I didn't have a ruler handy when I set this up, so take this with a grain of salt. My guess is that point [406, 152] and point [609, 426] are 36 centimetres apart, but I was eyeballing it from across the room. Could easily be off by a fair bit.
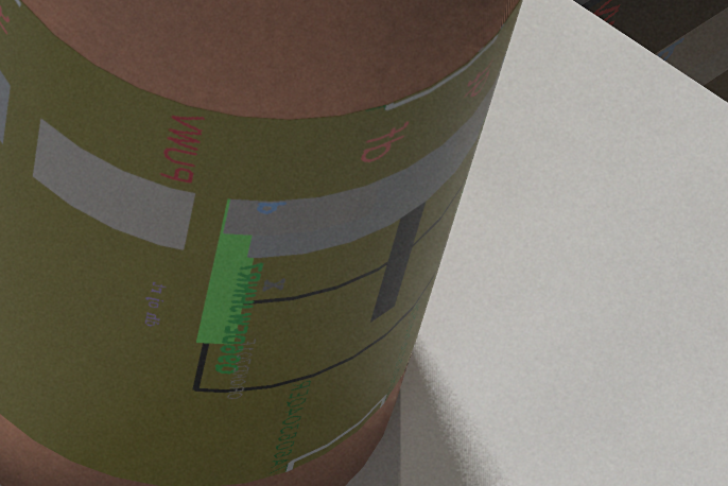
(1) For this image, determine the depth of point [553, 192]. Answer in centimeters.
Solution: 46.7 centimetres
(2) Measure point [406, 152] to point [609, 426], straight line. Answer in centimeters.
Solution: 8.8 centimetres
